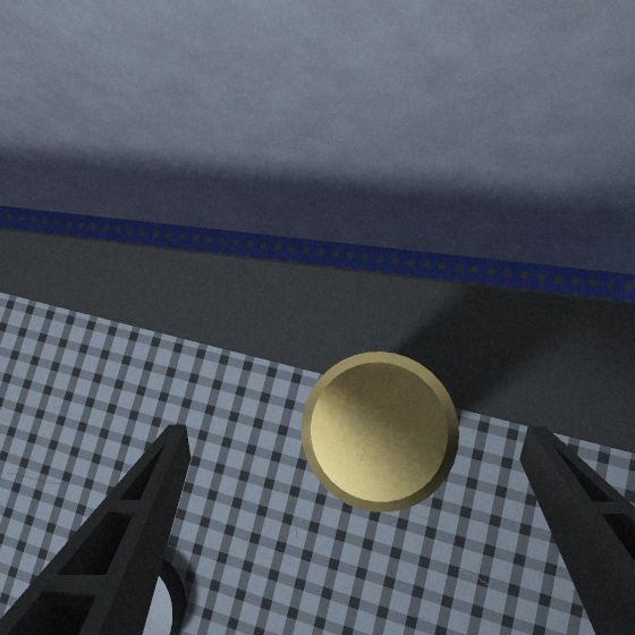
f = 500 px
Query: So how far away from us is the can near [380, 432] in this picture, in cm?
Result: 16.4 centimeters
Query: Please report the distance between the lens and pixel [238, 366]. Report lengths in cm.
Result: 31.4 centimeters
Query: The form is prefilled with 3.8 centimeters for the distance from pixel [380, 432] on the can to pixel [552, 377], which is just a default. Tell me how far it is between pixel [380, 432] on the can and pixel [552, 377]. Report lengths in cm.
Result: 16.6 centimeters
